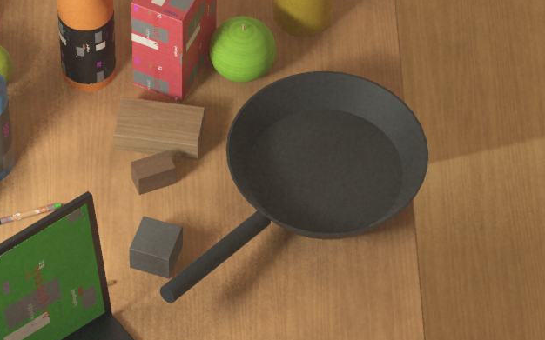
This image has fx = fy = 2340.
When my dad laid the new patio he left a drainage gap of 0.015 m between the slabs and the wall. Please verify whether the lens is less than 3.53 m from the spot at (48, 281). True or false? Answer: True.
